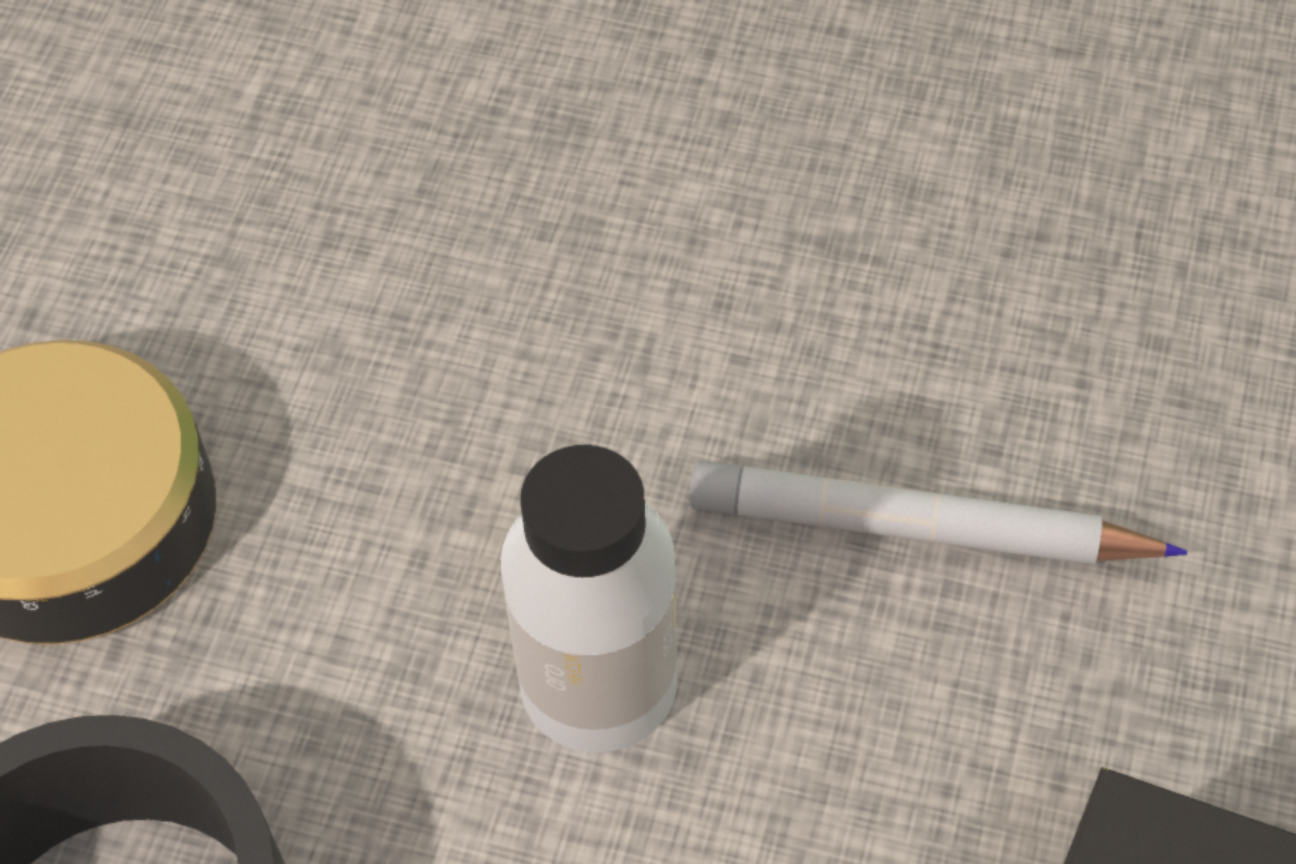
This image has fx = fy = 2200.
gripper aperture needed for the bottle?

43 mm.

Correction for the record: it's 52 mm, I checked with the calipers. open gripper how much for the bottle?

52 mm.

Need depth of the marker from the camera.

767 mm.

